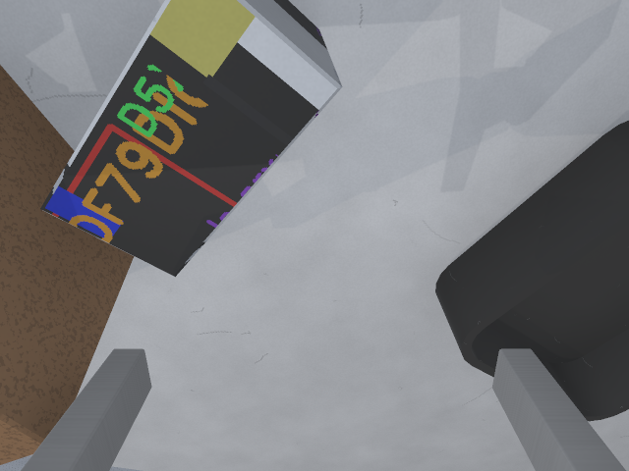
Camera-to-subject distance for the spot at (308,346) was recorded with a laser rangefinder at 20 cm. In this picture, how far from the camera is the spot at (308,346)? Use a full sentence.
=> Relative to the camera, the spot at (308,346) sits at a depth of 20 cm.
